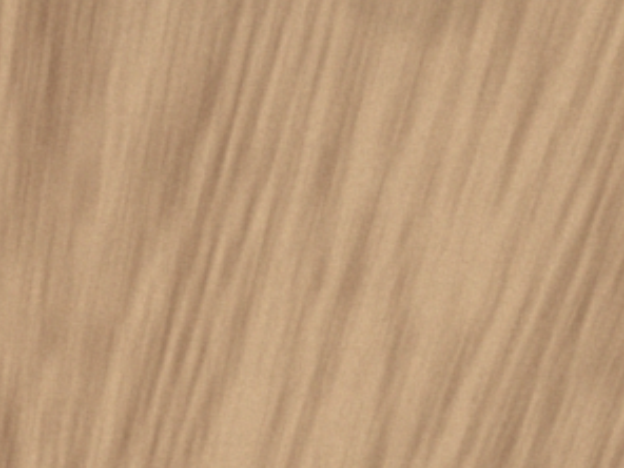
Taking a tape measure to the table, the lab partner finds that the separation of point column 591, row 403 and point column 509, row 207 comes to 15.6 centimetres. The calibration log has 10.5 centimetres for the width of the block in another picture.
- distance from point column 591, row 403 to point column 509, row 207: 15.6 centimetres.
